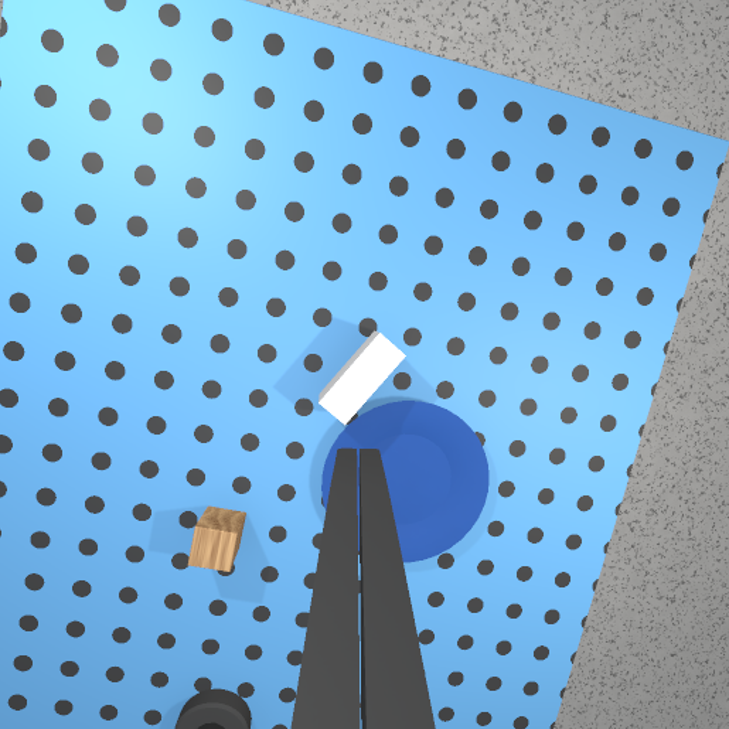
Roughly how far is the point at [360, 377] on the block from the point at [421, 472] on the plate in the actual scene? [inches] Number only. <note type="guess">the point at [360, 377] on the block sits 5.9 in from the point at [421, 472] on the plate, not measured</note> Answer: 6
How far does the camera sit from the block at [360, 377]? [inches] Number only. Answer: 15.2
